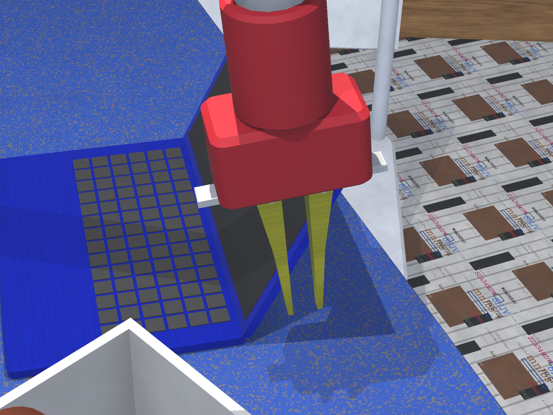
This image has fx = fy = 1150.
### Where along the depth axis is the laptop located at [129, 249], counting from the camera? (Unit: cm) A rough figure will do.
108 centimetres.

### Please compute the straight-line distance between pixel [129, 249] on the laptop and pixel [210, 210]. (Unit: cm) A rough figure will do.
9 centimetres.

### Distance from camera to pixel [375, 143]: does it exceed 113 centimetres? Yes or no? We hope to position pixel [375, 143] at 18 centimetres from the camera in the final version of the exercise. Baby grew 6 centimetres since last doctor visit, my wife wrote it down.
Yes.

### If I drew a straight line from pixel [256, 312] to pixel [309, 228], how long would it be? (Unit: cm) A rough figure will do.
22 centimetres.

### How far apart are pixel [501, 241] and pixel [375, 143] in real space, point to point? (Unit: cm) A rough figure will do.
64 centimetres.

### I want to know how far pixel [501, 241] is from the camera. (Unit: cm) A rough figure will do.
252 centimetres.

